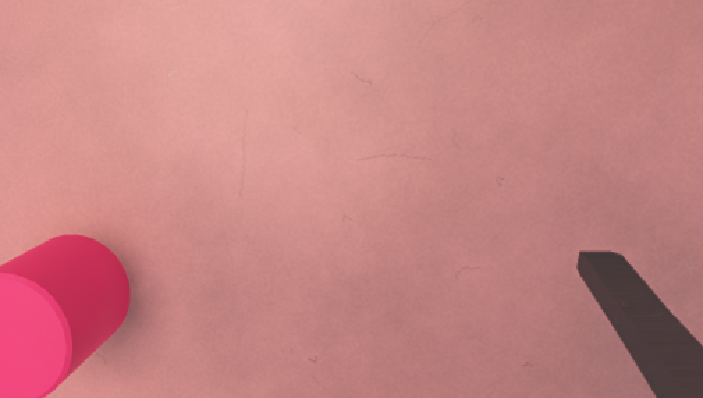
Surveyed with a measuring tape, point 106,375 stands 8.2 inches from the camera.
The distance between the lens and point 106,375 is 8.2 inches.
